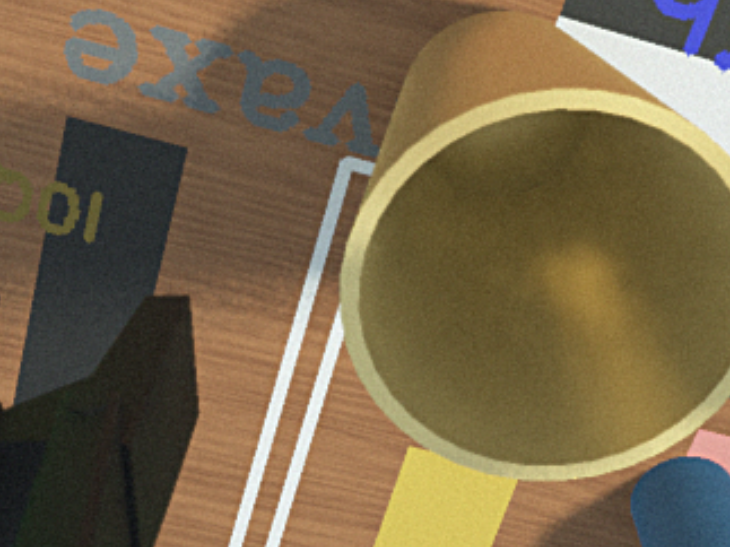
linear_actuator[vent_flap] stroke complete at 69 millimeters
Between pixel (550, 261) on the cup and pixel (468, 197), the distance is 34 millimeters.
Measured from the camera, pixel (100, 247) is 281 millimeters away.
